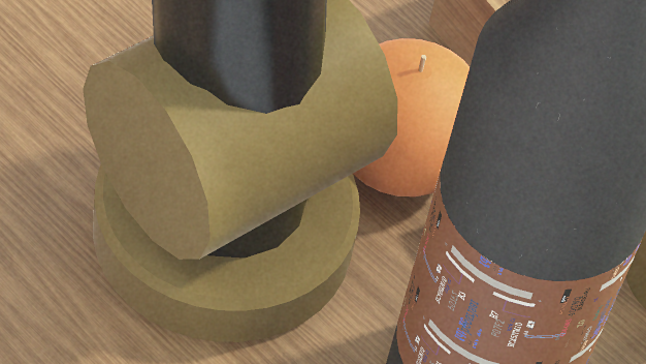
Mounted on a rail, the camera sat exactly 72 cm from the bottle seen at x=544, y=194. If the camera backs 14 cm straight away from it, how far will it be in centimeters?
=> 86 cm
